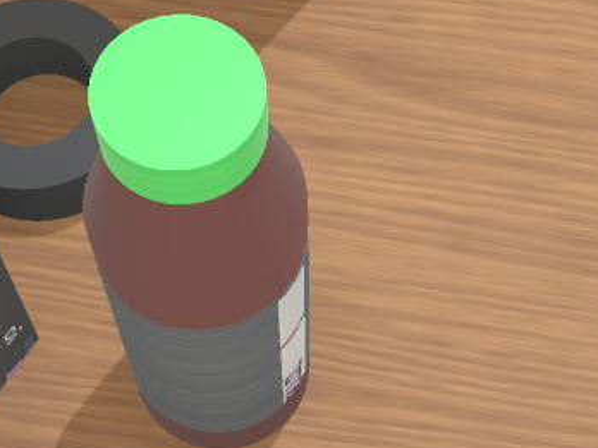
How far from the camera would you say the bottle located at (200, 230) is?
27.3 centimetres

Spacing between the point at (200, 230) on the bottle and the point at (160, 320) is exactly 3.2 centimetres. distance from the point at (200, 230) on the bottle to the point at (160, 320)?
3.2 centimetres

